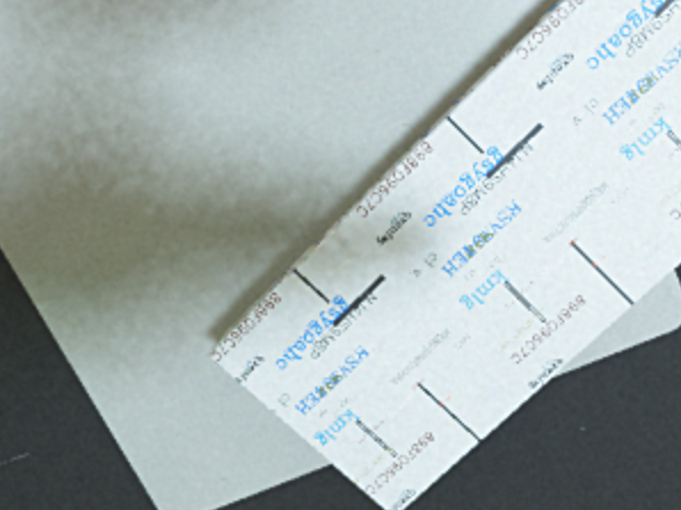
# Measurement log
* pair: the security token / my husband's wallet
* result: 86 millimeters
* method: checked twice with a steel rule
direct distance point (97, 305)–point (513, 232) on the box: 191 millimeters
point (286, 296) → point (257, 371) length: 36 millimeters
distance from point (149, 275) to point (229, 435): 84 millimeters
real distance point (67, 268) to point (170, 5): 125 millimeters
